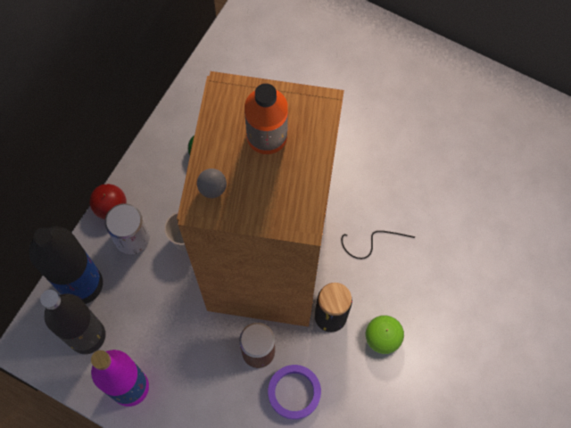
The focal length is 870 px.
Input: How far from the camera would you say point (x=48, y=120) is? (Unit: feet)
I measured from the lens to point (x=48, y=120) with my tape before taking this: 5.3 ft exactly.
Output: 5.3 ft.
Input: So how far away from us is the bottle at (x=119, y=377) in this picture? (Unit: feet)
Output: 4.3 ft.
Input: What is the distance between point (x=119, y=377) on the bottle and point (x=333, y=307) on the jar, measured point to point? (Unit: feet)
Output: 1.2 ft.
